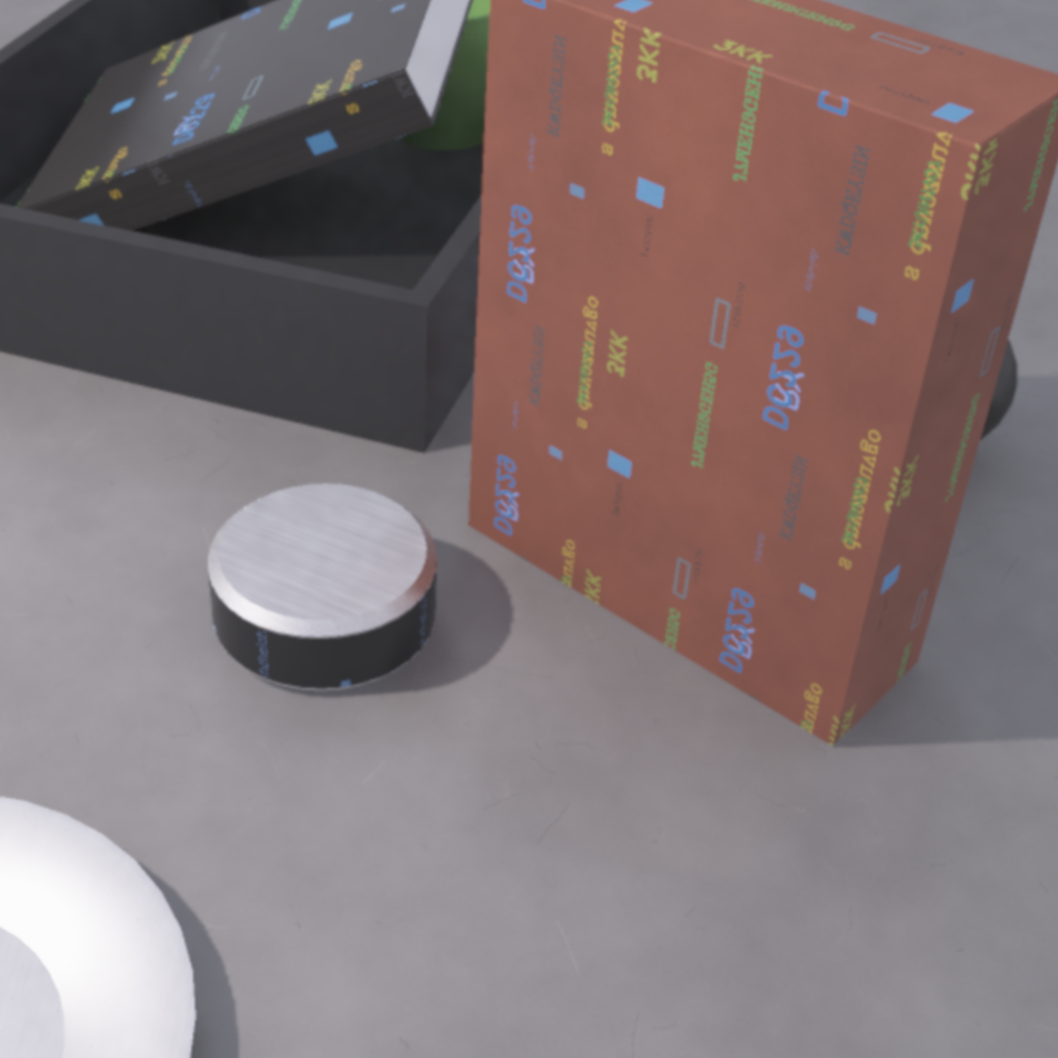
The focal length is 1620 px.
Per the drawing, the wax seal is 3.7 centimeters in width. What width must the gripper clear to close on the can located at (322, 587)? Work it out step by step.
Distance from the camera ≈ 58.6 cm
Opposite edges: (210, 586), (436, 586)
Span in the image = 436 - 210 = 226 px
Actual span = distance from the camera × span in the image / focal length = 58.6 × 226 / 1620 = 8.2 cm
